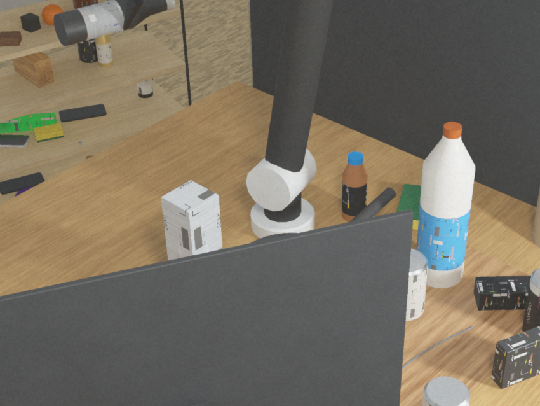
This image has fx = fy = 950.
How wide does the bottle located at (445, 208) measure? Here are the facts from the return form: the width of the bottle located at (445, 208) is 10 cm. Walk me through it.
Real size = 10.0 cm (given)
Answer: 10.0 cm
